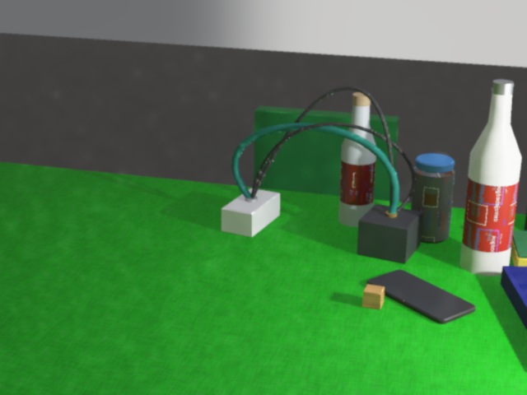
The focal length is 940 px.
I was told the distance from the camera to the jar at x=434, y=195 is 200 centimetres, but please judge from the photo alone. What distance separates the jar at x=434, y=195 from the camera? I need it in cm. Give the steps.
Physical size ≈ 6.8 cm
Endpoints: (411, 196), (452, 200)
Apparent size = sqrt((452 - 411)^2 + (200 - 196)^2) = 41 px
Depth = focal length * physical size / apparent size = 940 * 6.8 / 41 = 155.9 cm
